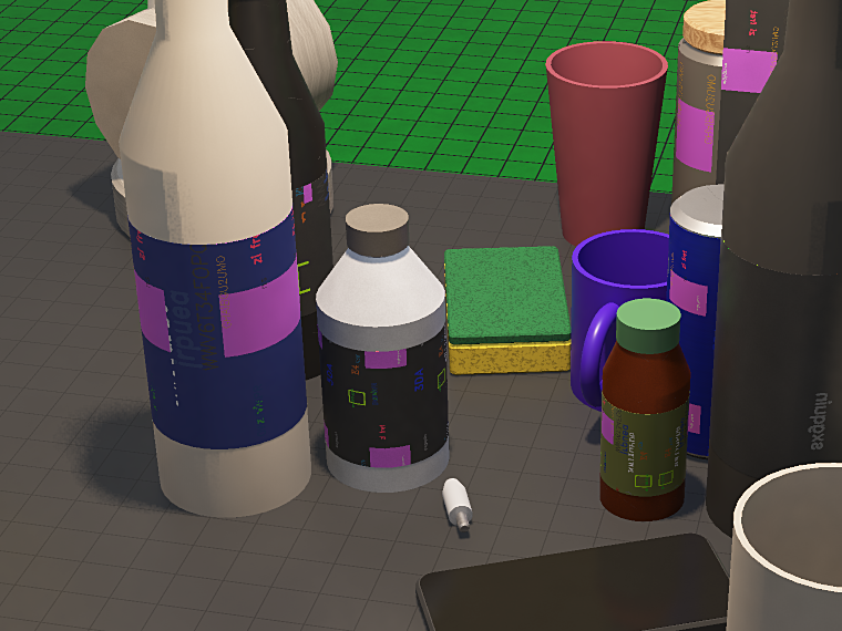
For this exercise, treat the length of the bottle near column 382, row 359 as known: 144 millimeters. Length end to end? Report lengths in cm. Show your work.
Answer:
True size ≈ 14.4 cm (from the question)
There's nothing to calculate: the length is 14.4 cm.
